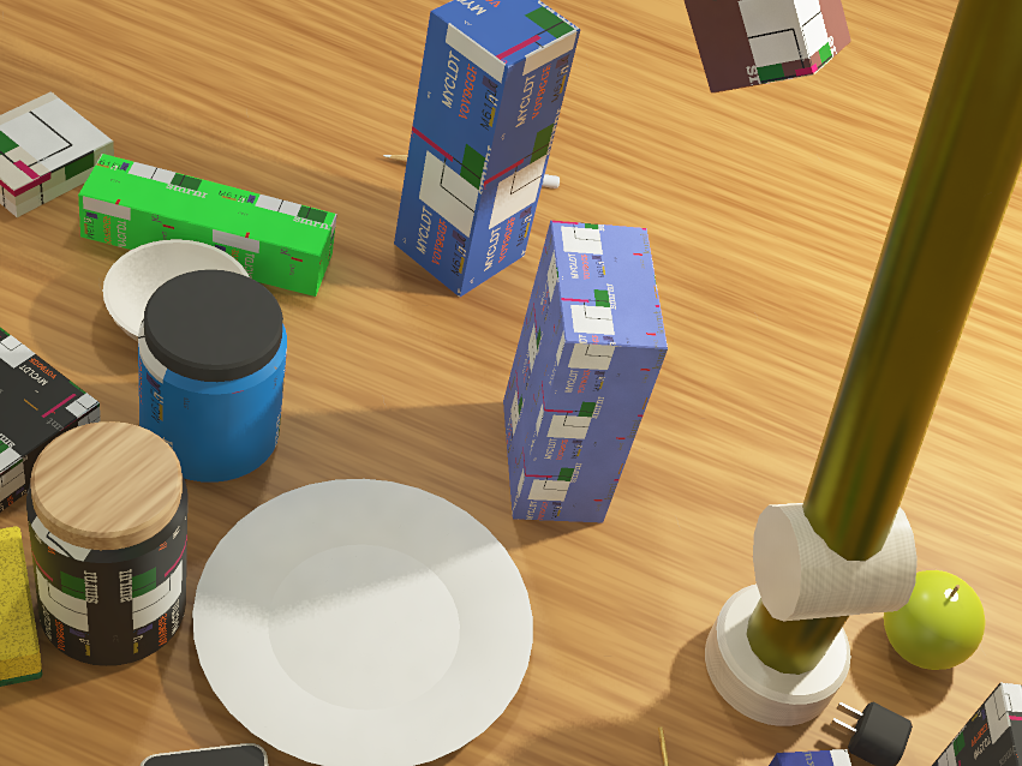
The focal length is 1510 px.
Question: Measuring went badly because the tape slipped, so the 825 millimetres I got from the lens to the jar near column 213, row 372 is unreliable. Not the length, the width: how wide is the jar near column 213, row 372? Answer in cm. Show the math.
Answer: Distance from the camera ≈ 90.0 cm
Opposite edges: (138, 375), (284, 375)
Size in the image = 284 - 138 = 146 px
Real size = distance from the camera · size in the image / focal length = 90.0 · 146 / 1510 = 8.7 cm
